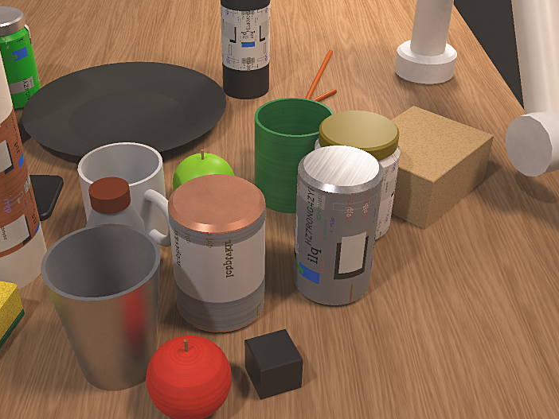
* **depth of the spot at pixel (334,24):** 109.8 cm.
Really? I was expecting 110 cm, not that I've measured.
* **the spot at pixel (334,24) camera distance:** 109.8 cm.
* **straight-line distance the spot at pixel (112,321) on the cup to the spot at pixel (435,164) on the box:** 35.3 cm.
